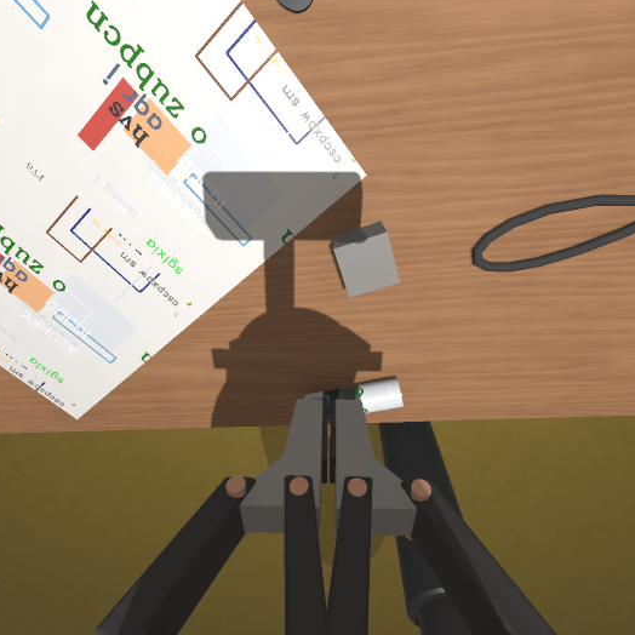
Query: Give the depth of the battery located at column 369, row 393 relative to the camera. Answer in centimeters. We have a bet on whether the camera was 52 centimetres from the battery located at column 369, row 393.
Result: 24.9
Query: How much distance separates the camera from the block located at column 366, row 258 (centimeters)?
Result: 19.1
